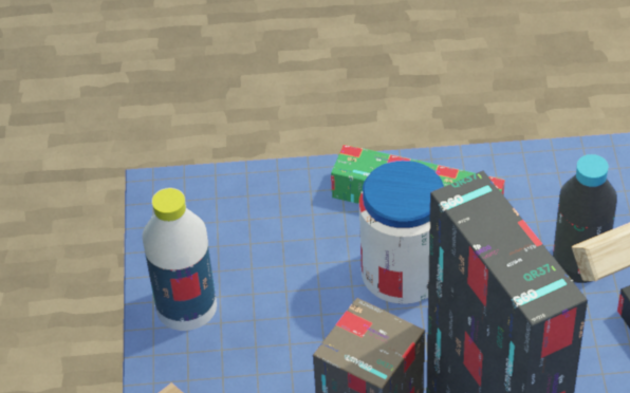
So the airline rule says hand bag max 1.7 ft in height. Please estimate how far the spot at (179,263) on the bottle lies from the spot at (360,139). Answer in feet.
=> 4.7 ft.
